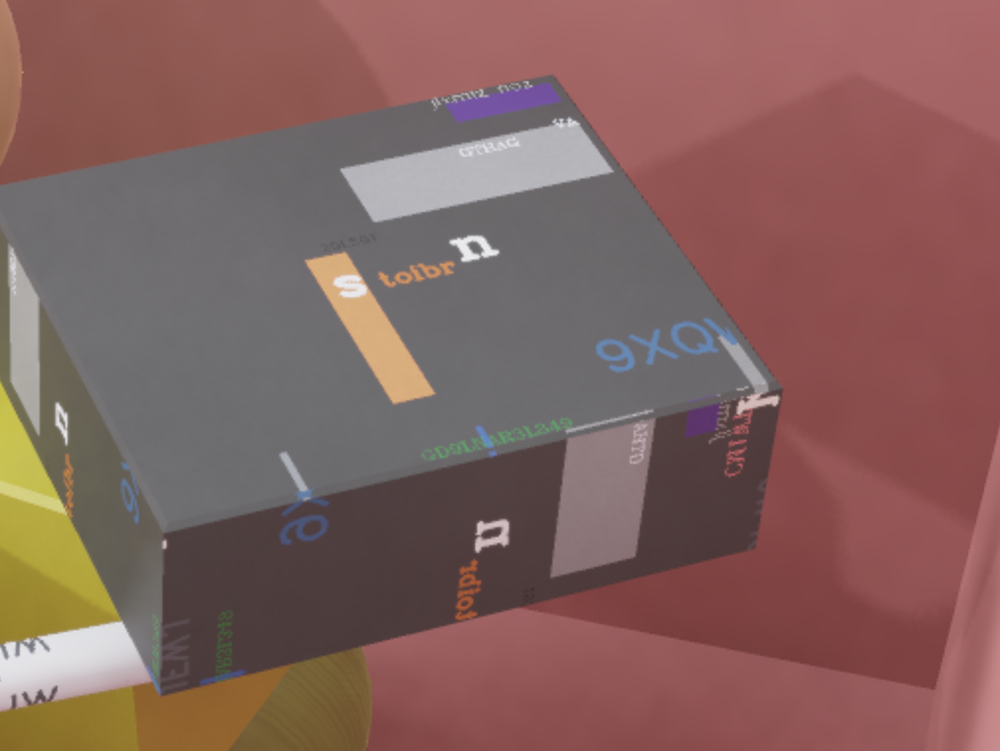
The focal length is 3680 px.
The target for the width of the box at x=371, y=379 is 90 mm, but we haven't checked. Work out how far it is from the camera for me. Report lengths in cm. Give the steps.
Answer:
Physical size ≈ 9.2 cm
Opposite edges: (36, 451), (705, 285)
Size in pixels = √((705 - 36)² + (451 - 285)²) = 689 px
Distance from the camera = focal length × physical size / size in pixels = 3680 × 9.2 / 689 = 49.1 cm
